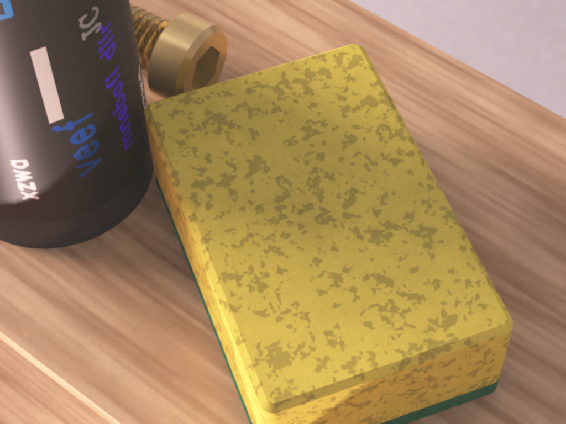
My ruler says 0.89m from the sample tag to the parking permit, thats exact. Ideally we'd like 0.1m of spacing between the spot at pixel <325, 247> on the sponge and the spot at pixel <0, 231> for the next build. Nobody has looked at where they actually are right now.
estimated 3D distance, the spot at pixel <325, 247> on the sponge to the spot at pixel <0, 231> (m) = 0.11
